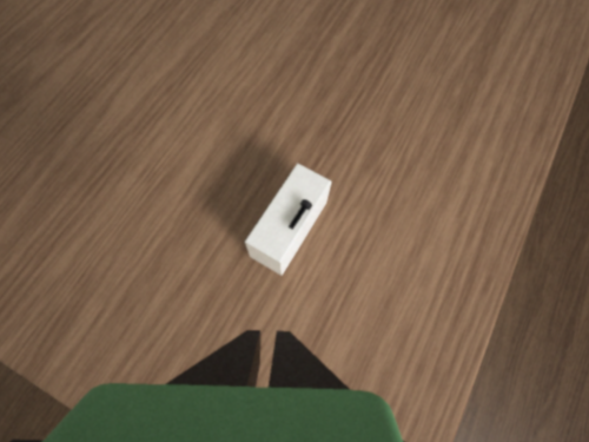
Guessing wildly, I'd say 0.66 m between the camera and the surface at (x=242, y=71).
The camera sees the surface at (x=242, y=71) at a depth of 0.33 m.
